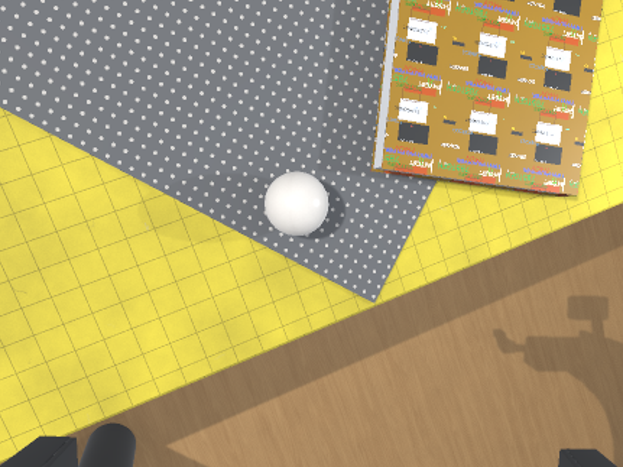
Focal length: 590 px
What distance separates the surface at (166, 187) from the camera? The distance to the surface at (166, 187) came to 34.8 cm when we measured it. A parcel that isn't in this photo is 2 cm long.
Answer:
34.8 cm.
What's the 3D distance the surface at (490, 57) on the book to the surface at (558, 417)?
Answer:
102 cm.
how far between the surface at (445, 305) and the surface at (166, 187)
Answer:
85.2 cm.
